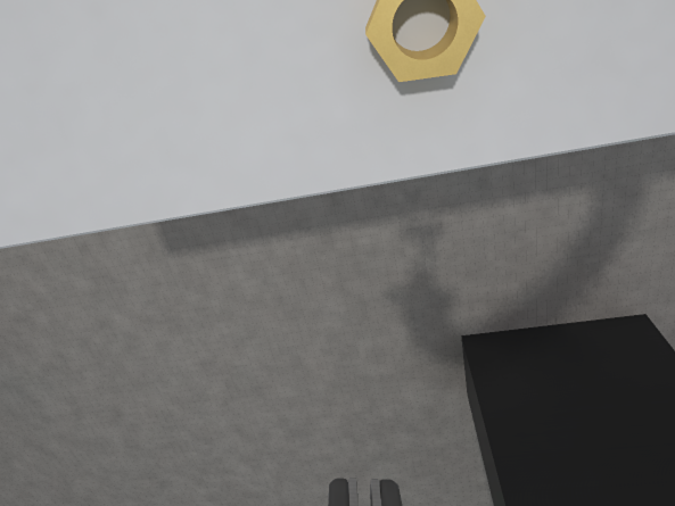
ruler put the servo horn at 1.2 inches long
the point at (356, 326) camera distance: 58.4 inches.
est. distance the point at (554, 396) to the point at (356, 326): 21.1 inches.
